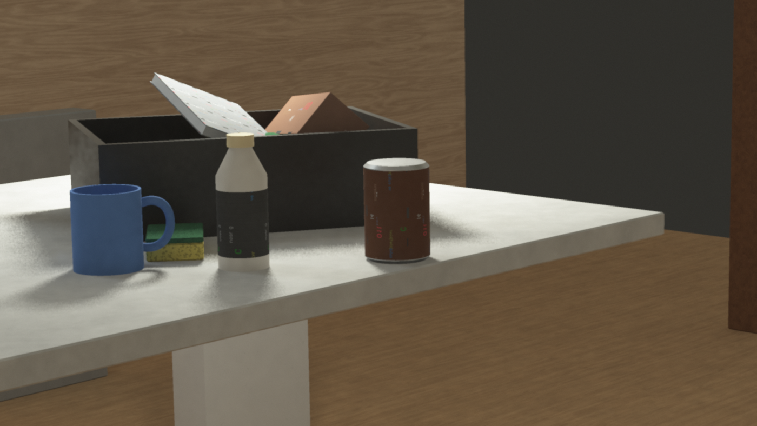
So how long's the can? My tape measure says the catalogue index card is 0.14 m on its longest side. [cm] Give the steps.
Distance from the camera ~ 188.2 cm
Edges: (396, 158), (397, 263)
Size in pixels = sqrt((397 - 396)**2 + (263 - 158)**2) = 105 px
Focal length ~ 1690 px
Real size = distance from the camera * size in pixels / focal length = 188.2 * 105 / 1690 = 11.7 cm
